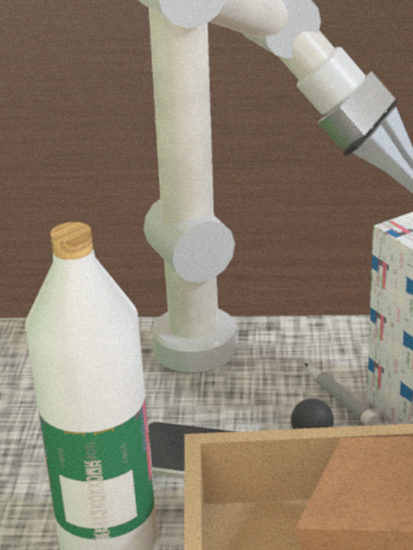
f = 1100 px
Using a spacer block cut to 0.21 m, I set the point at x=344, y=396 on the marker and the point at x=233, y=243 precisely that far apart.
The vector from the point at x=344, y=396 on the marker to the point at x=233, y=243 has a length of 0.21 m.
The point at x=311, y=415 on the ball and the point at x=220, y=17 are 0.43 m apart.
